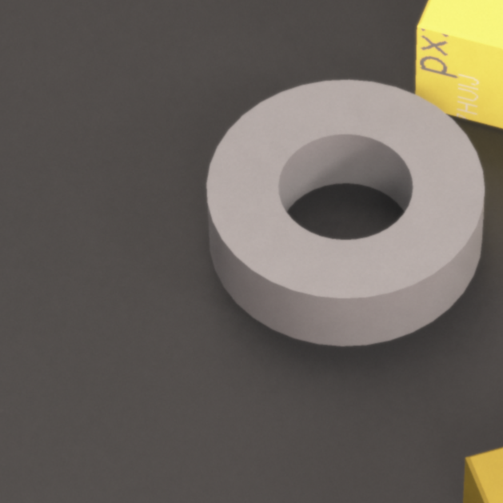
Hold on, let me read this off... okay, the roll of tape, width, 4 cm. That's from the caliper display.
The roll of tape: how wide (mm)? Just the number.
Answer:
40
